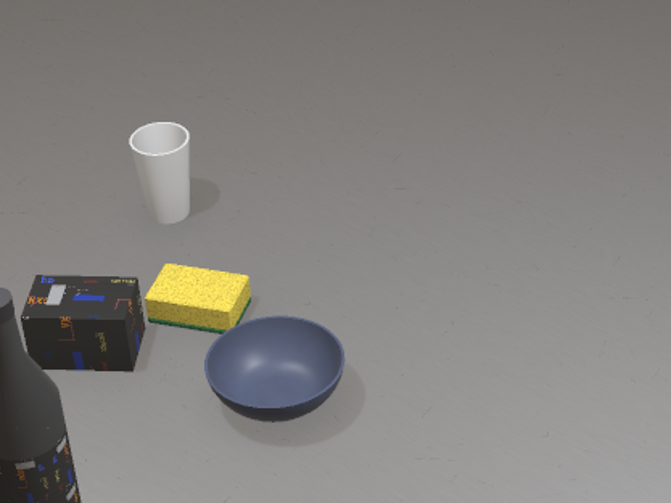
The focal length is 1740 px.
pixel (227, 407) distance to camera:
1.77m
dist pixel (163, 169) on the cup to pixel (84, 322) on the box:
0.26m
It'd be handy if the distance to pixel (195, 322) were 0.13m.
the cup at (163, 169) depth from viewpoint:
1.97m
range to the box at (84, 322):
1.79m
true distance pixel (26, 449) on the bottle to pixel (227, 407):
0.31m
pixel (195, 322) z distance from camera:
1.86m
